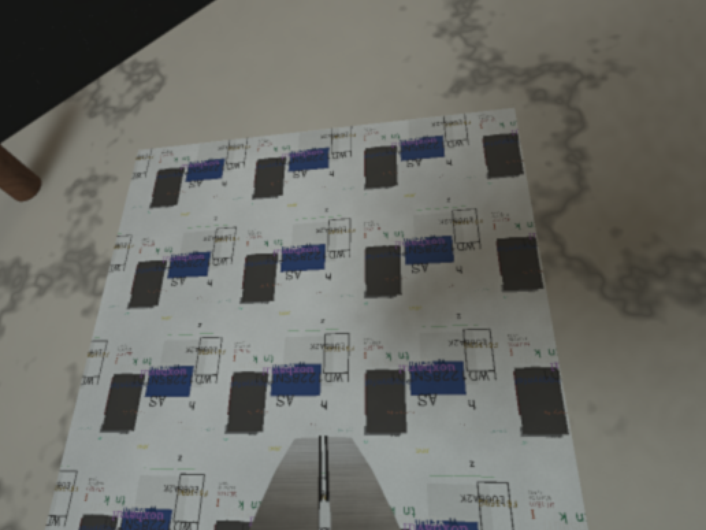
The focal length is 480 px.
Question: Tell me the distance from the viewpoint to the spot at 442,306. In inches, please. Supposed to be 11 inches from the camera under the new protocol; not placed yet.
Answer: about 8 inches

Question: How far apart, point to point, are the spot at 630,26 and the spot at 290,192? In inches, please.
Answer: about 8 inches

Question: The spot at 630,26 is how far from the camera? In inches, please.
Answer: about 10 inches

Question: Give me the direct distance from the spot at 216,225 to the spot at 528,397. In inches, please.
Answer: about 7 inches

